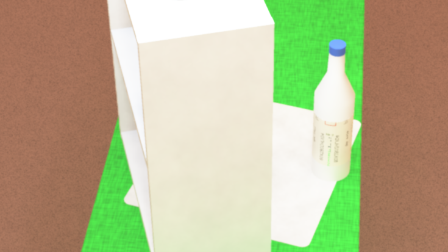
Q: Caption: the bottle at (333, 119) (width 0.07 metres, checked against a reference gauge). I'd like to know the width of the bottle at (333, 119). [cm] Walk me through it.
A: True size = 7.0 cm (your figure)
Answer: 7.0 cm
